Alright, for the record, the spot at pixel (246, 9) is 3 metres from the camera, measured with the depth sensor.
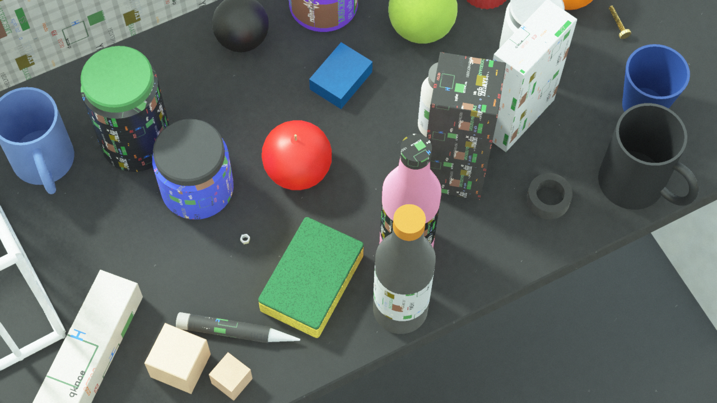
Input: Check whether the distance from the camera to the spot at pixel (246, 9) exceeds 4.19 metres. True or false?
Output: false
